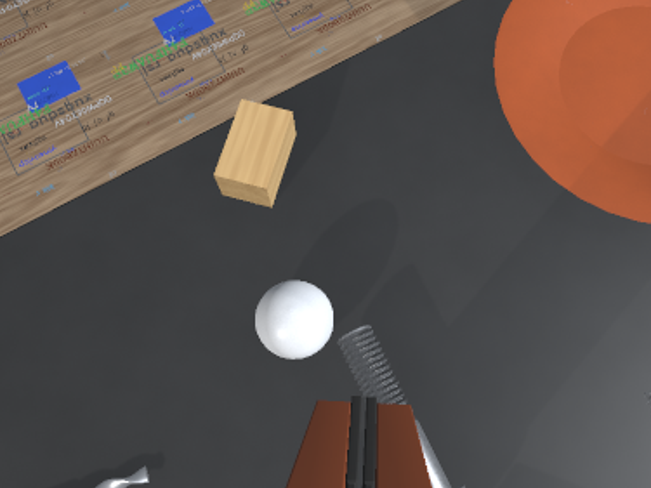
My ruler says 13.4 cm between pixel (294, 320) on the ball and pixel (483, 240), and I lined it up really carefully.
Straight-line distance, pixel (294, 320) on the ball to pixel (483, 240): 13.4 cm.
